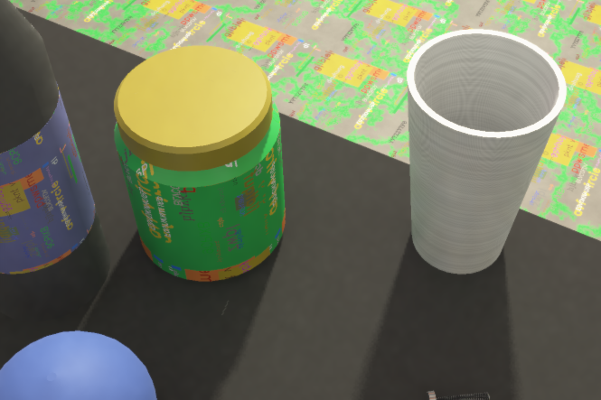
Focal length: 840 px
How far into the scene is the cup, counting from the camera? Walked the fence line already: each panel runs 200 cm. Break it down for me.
Real size ≈ 6.0 cm
Edges: (408, 123), (532, 176)
Size in pixels = √((532 - 408)² + (176 - 123)²) = 135 px
Distance = focal length · real size / size in pixels = 840 · 6.0 / 135 = 37.3 cm
